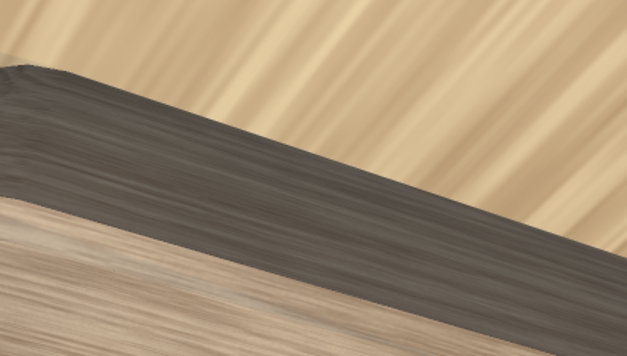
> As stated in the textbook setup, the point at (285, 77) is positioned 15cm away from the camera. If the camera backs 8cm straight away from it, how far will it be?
23cm
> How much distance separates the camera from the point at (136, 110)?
14.1cm
